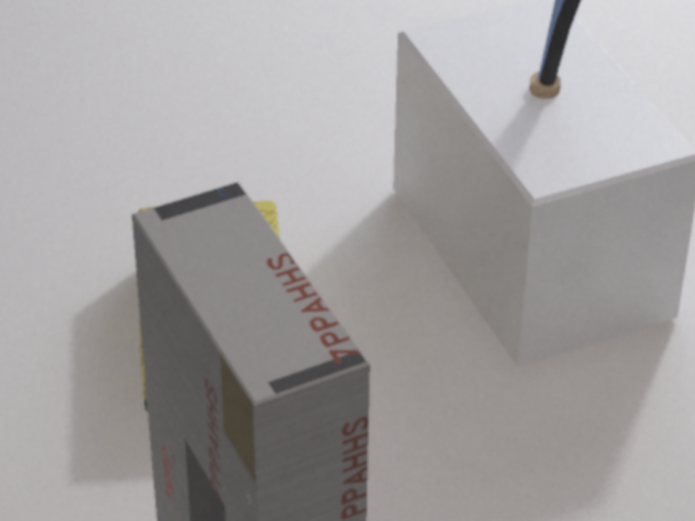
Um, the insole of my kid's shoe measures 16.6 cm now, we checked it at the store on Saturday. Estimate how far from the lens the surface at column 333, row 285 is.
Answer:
The camera sees the surface at column 333, row 285 at a depth of 86.1 cm.
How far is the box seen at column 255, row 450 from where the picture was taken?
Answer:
The box seen at column 255, row 450 has a depth from the camera of 59 cm.
